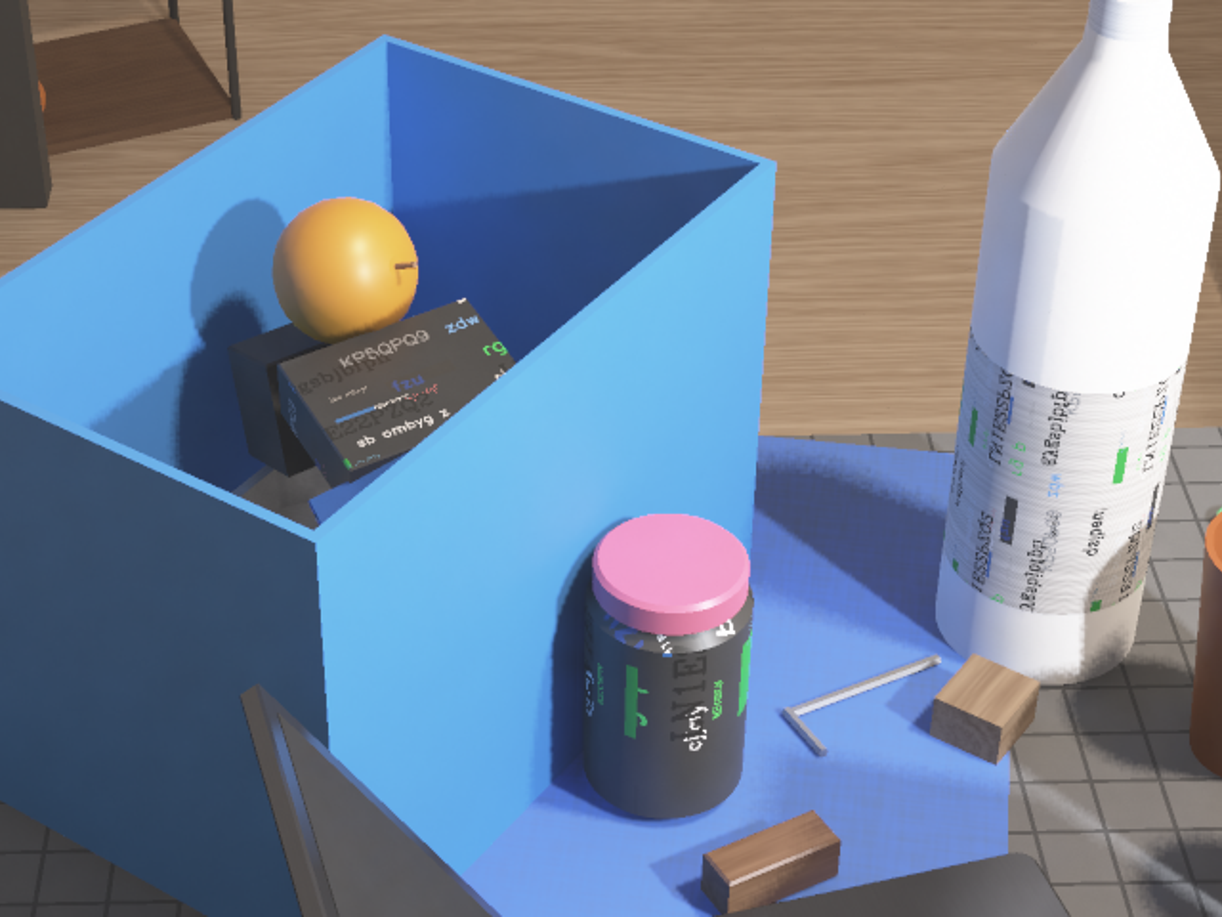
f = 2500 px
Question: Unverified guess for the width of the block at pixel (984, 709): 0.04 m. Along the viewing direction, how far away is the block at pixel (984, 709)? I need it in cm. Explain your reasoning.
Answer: Real size: about 3.8 cm
Opposite edges: (942, 689), (1026, 727)
Size in the image = sqrt((1026 - 942)^2 + (727 - 689)^2) = 92 px
Distance = focal length * real size / size in the image = 2500 * 3.8 / 92 = 103.3 cm
